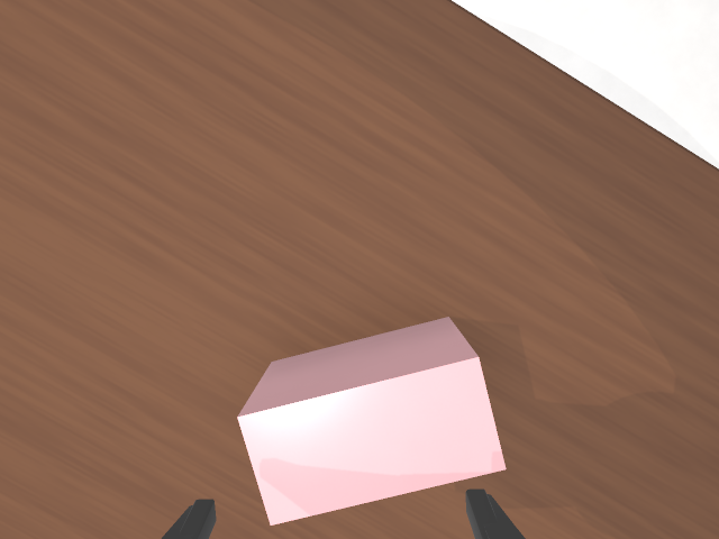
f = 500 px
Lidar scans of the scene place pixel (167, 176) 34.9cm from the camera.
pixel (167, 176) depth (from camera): 34.9cm.
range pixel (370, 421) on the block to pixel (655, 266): 23.4cm.
